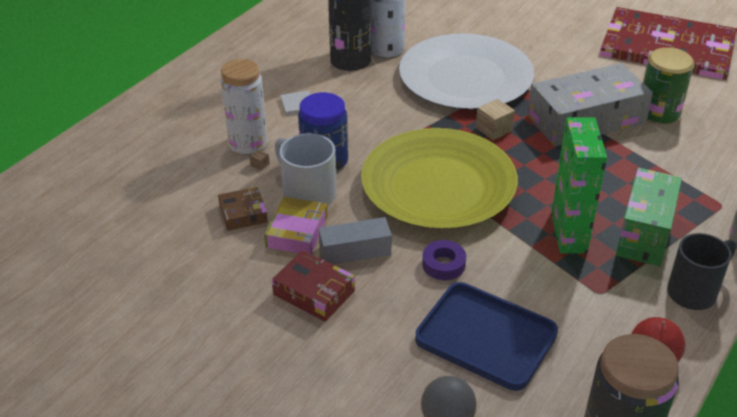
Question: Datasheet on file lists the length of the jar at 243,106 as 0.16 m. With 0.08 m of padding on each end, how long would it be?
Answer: 0.32 m

